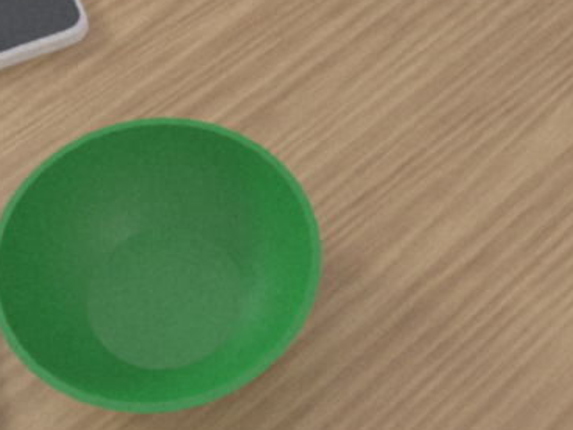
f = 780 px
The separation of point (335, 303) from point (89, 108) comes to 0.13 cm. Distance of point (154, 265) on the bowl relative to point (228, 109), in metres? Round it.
0.08 metres.
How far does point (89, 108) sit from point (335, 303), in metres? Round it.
Roughly 0.13 metres. The 0.13 cm figure must have the wrong number or unit.
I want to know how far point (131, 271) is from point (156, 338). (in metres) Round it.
0.03 metres.
